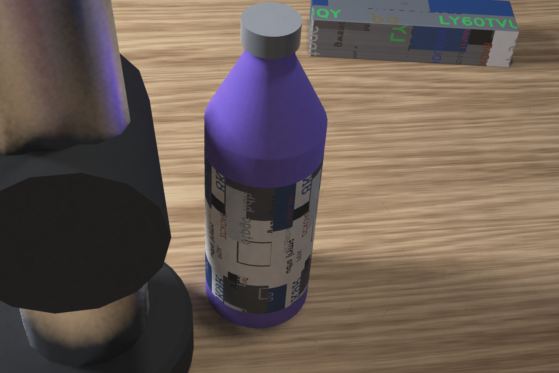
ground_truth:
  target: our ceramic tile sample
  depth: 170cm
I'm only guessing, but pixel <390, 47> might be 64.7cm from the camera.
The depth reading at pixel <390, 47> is 74.8cm.
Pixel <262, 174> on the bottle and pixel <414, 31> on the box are 33cm apart.
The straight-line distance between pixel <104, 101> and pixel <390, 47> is 41.9cm.
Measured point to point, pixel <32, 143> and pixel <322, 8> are 42.2cm apart.
